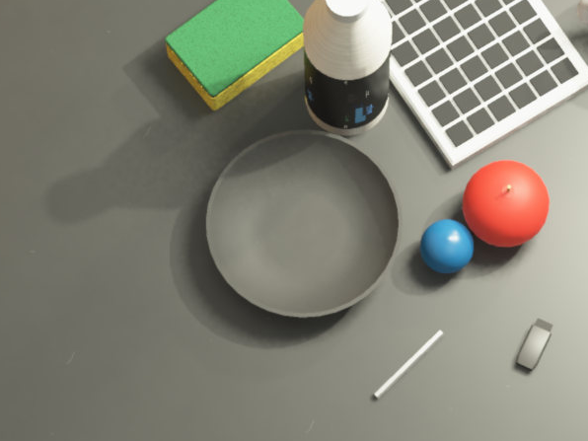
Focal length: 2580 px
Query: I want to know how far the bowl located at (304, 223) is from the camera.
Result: Approximately 1.93m.
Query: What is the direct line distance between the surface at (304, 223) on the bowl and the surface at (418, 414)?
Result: Approximately 0.17m.
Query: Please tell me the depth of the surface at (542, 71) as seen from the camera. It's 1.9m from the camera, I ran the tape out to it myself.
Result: 1.9m.
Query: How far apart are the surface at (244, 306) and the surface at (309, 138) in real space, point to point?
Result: Approximately 0.13m.
